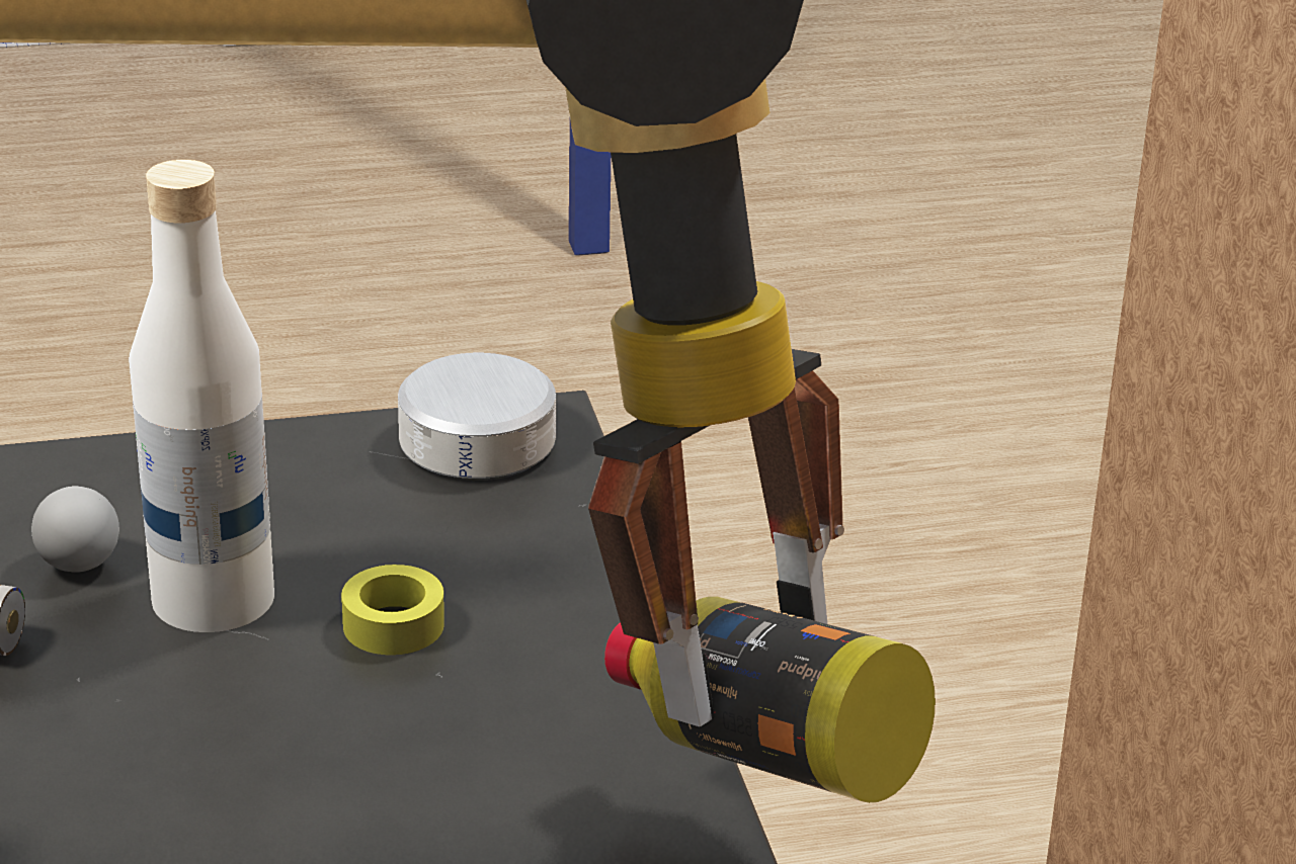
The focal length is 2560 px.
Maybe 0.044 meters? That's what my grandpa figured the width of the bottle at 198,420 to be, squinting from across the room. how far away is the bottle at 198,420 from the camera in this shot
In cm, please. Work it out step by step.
Real span ≈ 5.9 cm
Edges: (133, 401), (261, 390)
Apparent span = √((261 − 133)² + (401 − 390)²) = 128 px
Distance = focal length × real span / apparent span = 2560 × 5.9 / 128 = 118.0 cm
